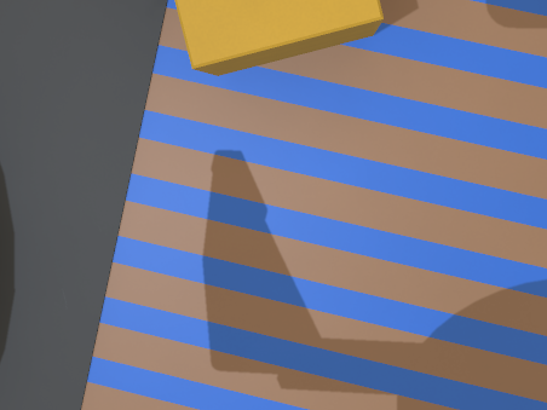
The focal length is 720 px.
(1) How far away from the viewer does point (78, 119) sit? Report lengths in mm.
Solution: Around 231 millimetres.
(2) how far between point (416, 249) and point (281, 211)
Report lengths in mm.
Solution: Around 44 millimetres.
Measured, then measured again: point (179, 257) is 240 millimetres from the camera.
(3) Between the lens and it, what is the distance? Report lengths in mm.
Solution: 240 millimetres.
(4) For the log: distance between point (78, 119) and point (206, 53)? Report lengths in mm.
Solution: Around 70 millimetres.
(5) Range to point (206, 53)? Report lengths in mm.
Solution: Around 185 millimetres.
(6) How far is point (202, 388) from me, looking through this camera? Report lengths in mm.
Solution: Around 246 millimetres.
